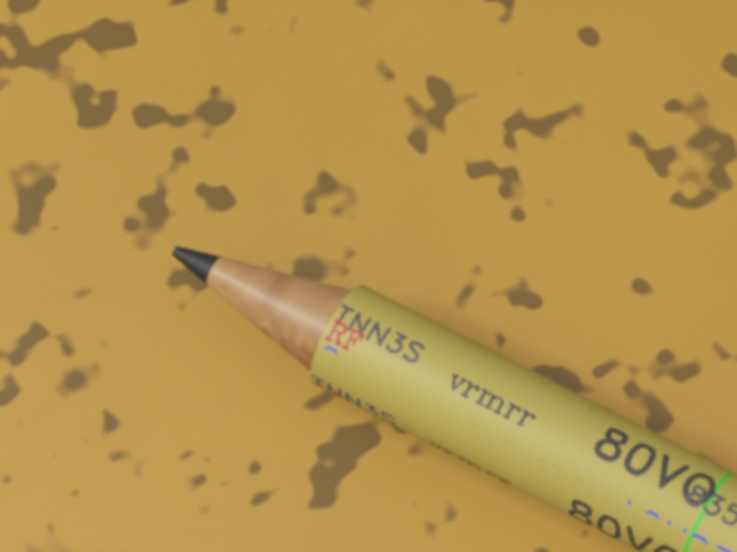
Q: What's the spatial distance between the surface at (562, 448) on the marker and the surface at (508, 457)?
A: Approximately 0.7 cm.
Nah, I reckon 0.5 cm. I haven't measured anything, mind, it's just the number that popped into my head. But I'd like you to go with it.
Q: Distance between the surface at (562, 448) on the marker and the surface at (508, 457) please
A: Approximately 0.7 cm.
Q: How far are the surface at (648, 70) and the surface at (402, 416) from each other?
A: Approximately 6.4 cm.
